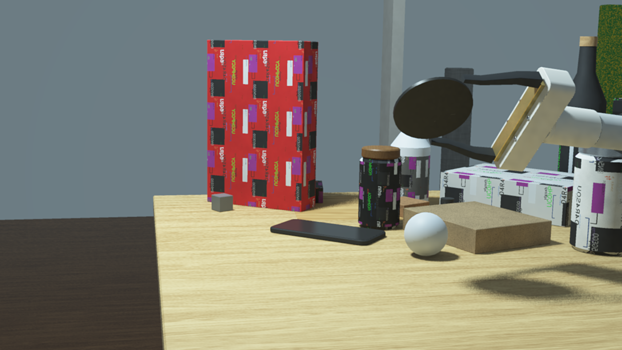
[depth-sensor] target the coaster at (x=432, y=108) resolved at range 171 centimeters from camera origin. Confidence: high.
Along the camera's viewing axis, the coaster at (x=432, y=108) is 171 centimeters out.
